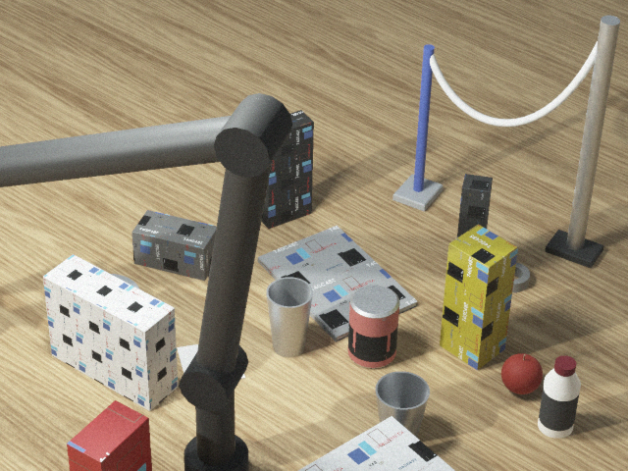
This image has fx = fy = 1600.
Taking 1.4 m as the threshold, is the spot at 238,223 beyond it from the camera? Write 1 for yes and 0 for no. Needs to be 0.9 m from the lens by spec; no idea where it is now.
1
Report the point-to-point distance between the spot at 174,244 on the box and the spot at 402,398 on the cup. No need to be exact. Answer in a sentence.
The straight-line distance between the spot at 174,244 on the box and the spot at 402,398 on the cup is 0.5 m.
